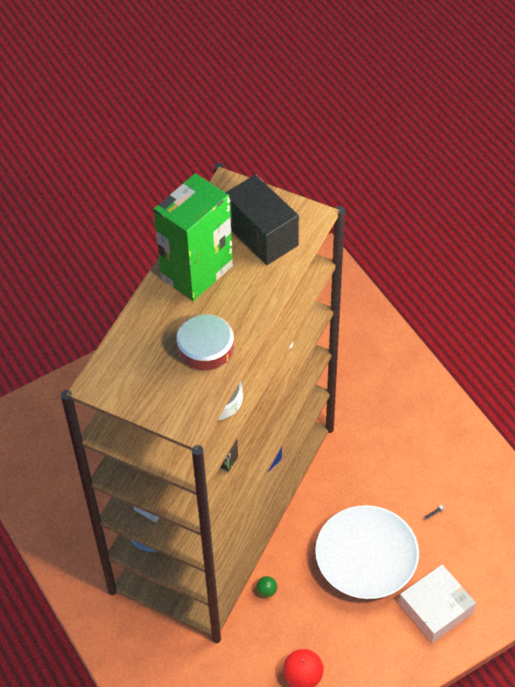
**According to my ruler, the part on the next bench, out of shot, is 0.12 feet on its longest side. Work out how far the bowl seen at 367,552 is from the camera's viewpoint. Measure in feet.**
approx. 8.9 feet

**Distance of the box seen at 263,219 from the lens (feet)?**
approx. 7.2 feet

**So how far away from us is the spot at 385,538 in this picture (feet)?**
approx. 8.9 feet

